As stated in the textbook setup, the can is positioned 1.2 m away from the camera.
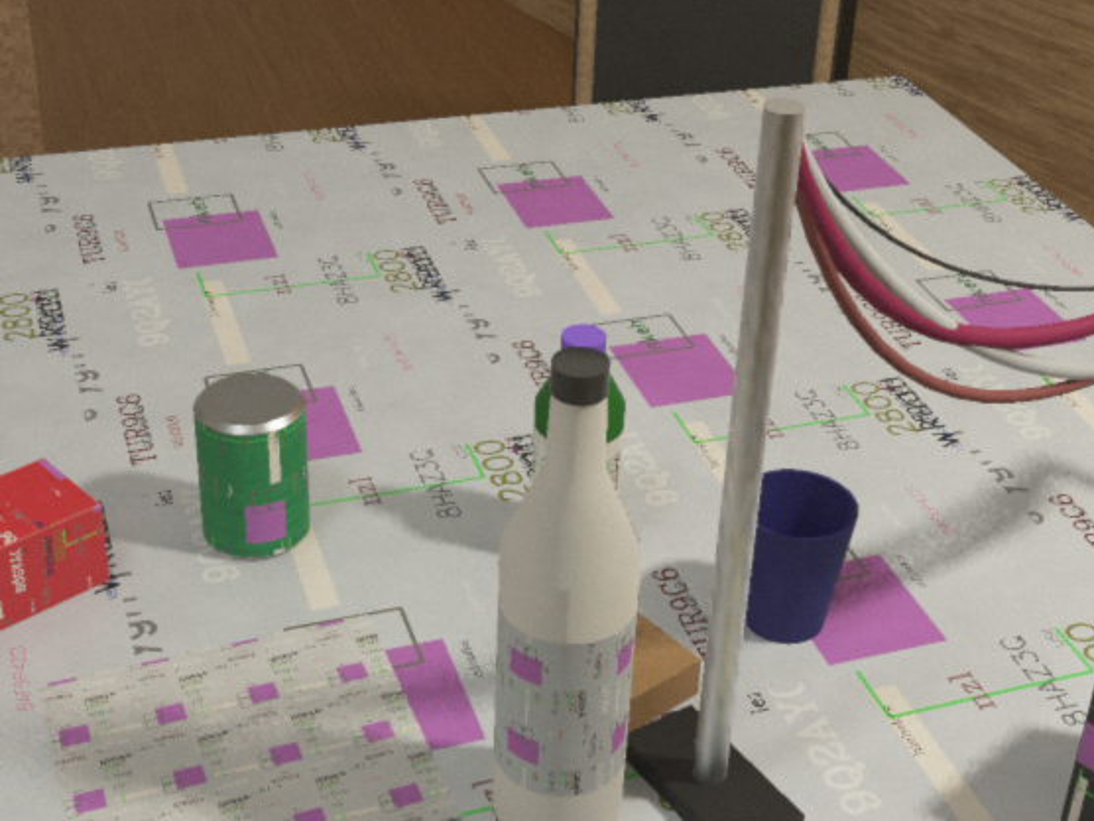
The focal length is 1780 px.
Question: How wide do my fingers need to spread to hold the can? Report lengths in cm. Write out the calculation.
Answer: Distance from the camera ≈ 120.0 cm (from the question)
Edge pixels: (197, 467), (307, 463)
Span in pixels = √((307 - 197)² + (467 - 463)²) = 110 px
Physical span = distance from the camera × span in pixels / focal length = 120.0 × 110 / 1780 = 7.4 cm
